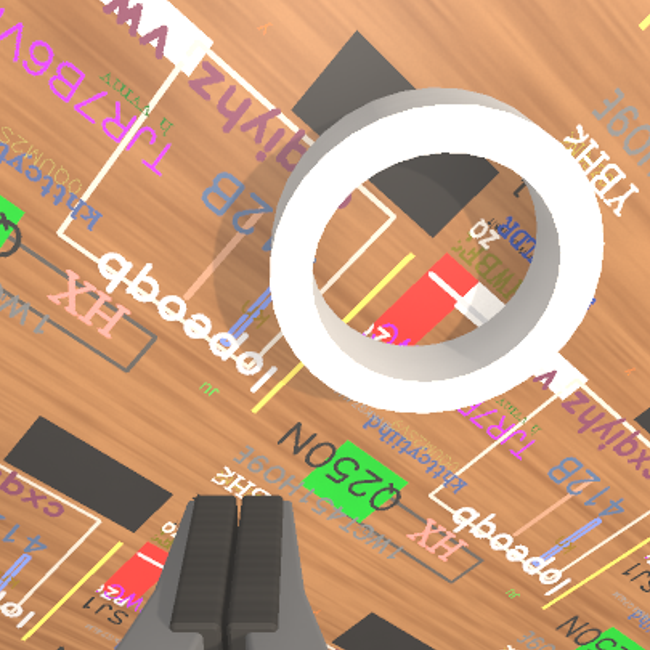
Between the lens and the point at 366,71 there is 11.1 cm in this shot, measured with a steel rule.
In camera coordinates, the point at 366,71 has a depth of 11.1 cm.
